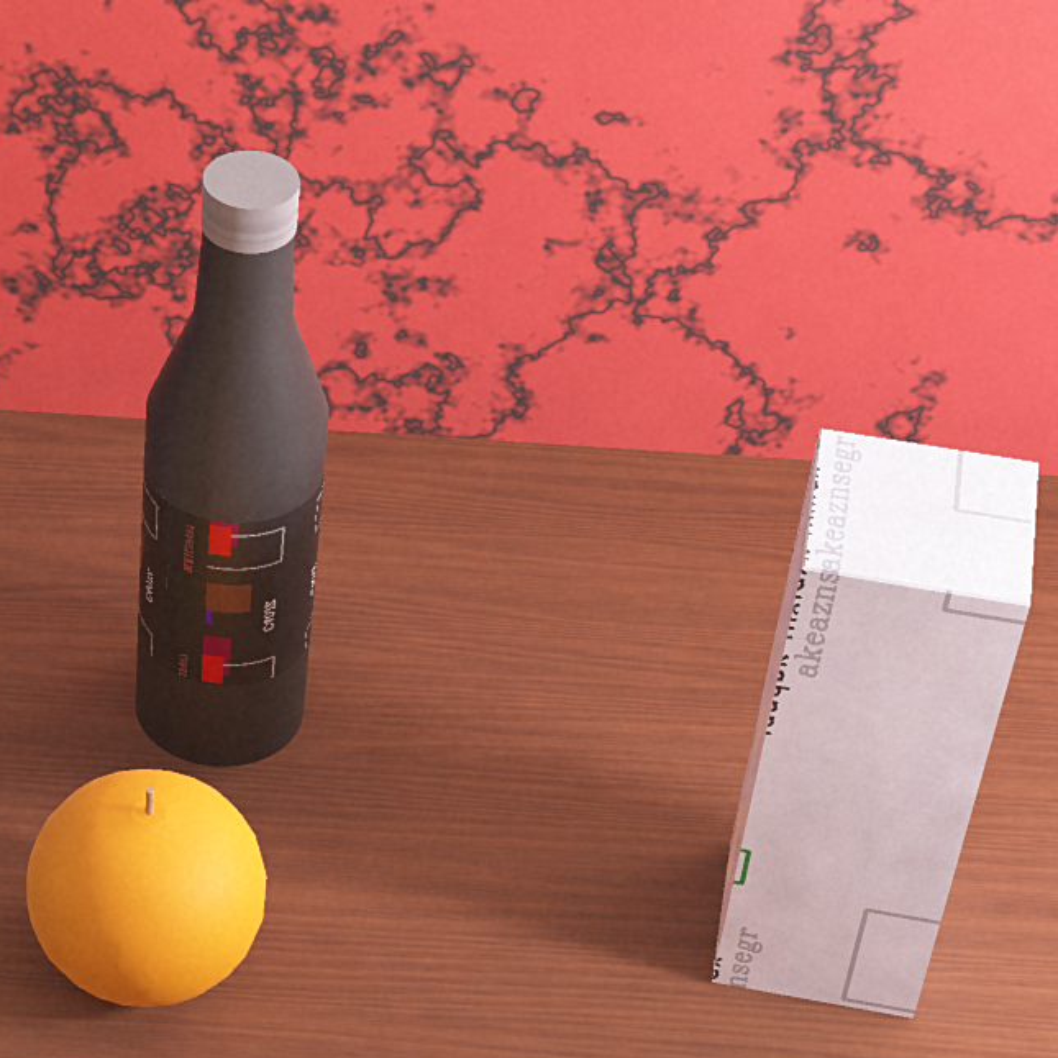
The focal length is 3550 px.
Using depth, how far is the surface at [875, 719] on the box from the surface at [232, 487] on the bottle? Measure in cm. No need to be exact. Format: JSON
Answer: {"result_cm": 22}
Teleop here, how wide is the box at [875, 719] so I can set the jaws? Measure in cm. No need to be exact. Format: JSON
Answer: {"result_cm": 7}
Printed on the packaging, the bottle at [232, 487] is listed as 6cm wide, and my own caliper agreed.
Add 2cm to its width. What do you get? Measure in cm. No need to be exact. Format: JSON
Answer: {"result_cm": 8}
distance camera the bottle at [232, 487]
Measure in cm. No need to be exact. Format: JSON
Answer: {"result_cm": 118}
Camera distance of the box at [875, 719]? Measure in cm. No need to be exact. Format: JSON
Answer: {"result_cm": 111}
